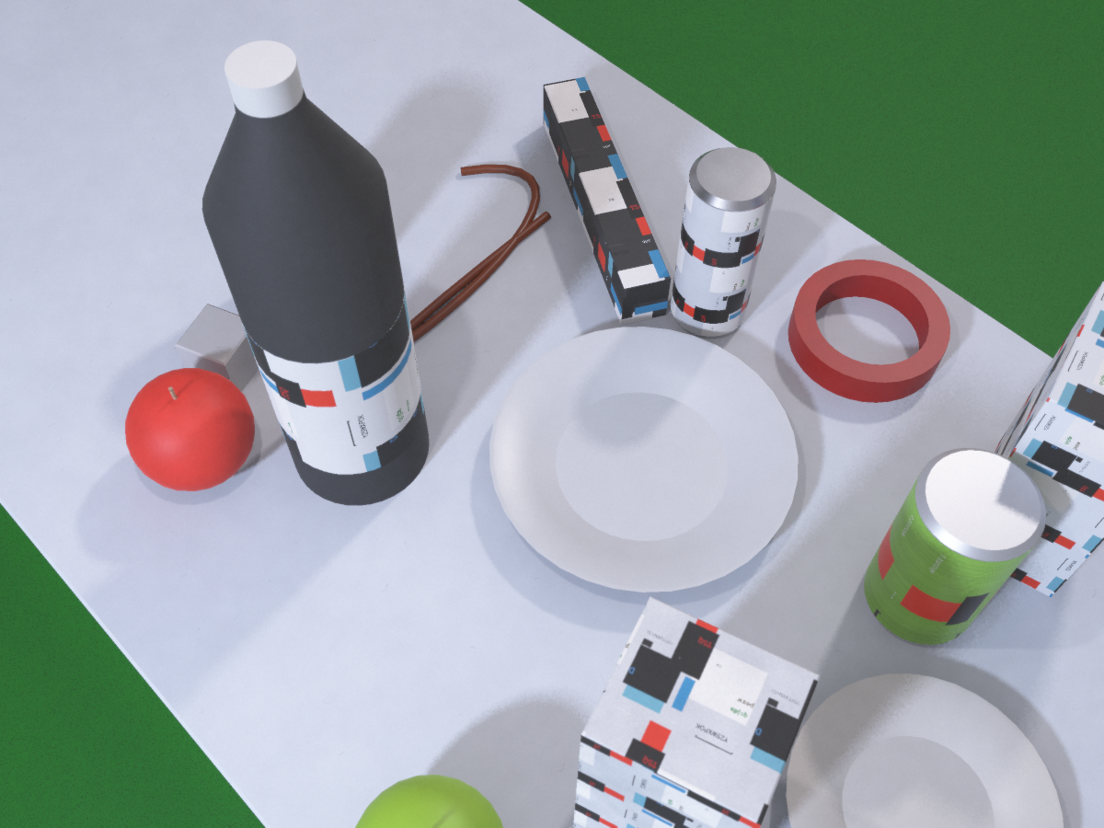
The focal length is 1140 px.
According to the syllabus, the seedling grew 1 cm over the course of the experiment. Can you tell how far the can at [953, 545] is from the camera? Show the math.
Real size ~ 6.4 cm
Edges: (901, 506), (1000, 586)
Size in the image = sqrt((1000 - 901)**2 + (586 - 506)**2) = 127 px
Depth = focal length * real size / size in the image = 1140 * 6.4 / 127 = 57.4 cm
